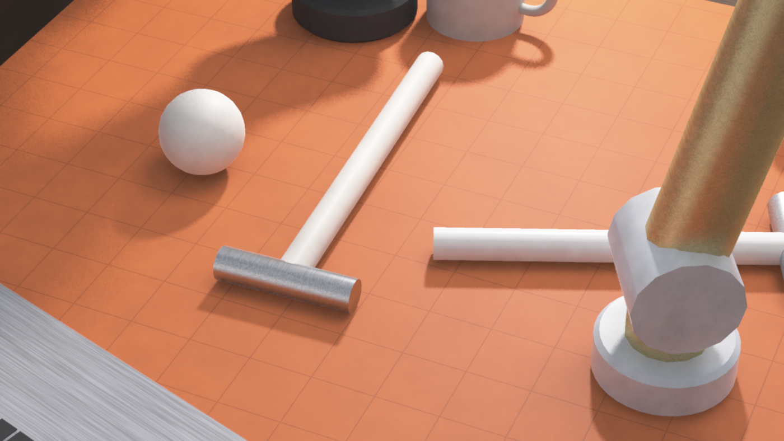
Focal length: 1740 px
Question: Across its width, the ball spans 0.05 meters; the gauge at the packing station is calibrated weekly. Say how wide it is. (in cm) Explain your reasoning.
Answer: Physical size = 5.0 cm (from the question)
Answer: 5.0 cm
